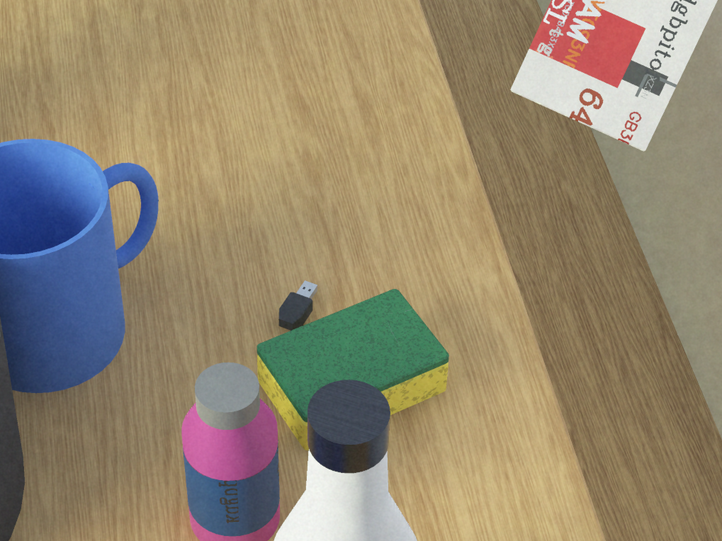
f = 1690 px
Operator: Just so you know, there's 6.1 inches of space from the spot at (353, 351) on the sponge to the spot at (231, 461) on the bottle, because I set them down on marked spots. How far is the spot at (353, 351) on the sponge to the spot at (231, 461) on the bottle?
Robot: 6.1 inches
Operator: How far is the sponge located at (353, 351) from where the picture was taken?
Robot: 42.6 inches from the camera.
